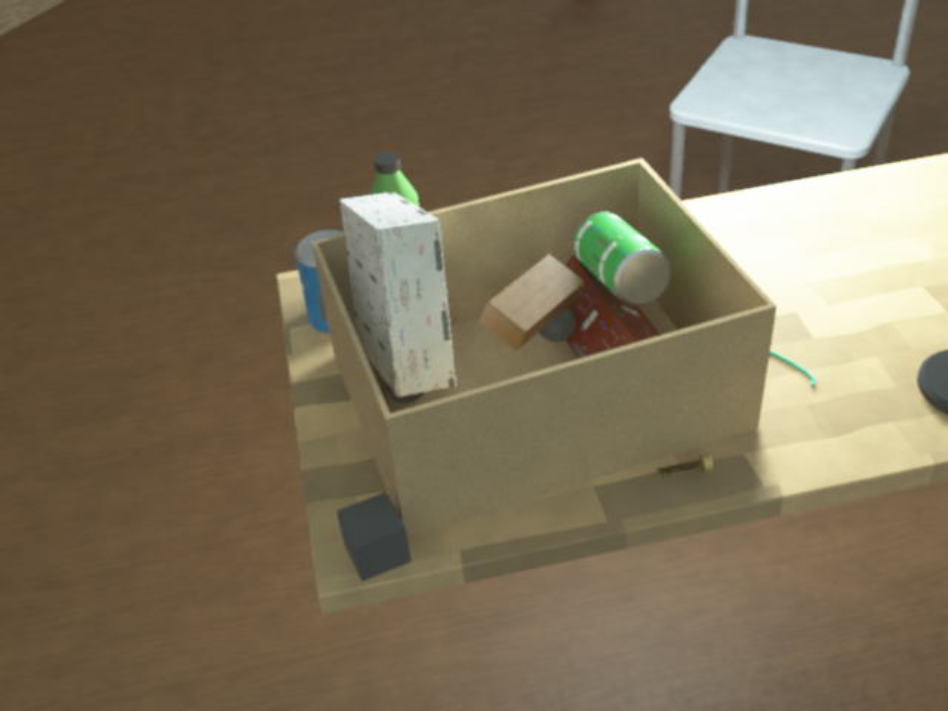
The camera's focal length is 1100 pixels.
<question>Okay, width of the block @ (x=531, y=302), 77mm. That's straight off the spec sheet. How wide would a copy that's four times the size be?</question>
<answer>308mm</answer>
